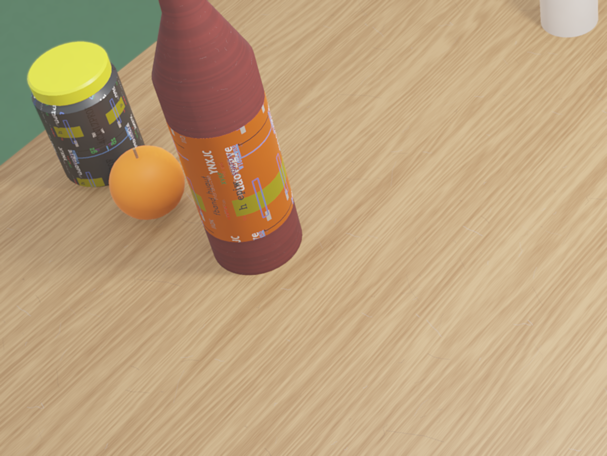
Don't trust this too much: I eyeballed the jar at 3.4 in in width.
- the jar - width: 3 in
